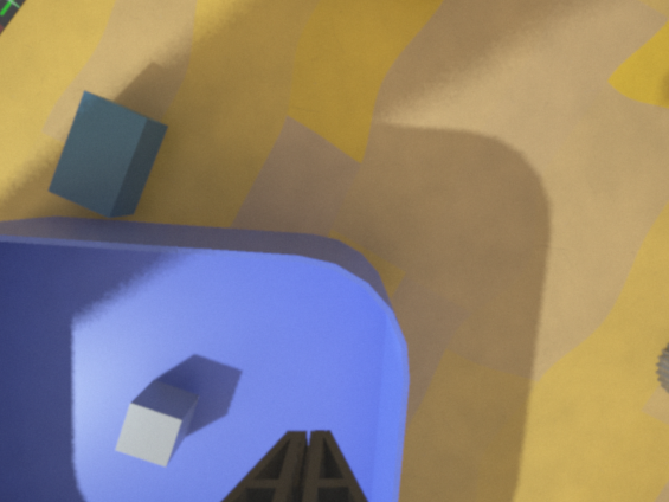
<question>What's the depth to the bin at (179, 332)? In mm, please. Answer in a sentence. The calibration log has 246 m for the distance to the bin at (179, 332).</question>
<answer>246 m can't be right. It looks like about 246 mm.</answer>
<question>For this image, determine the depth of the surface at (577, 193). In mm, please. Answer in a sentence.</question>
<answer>I'd say 232 mm.</answer>
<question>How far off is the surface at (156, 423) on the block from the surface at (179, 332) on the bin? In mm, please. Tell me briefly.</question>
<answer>roughly 47 mm</answer>
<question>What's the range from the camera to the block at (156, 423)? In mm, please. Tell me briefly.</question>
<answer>Somewhere near 225 mm.</answer>
